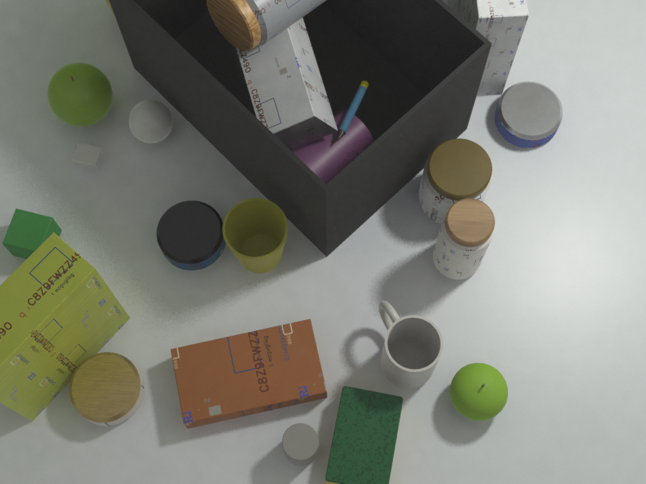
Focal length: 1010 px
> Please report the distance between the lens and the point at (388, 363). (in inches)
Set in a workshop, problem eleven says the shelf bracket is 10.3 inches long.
45.8 inches.
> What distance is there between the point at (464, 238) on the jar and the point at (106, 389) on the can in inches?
18 inches.
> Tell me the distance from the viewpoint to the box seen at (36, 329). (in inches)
41.3 inches.
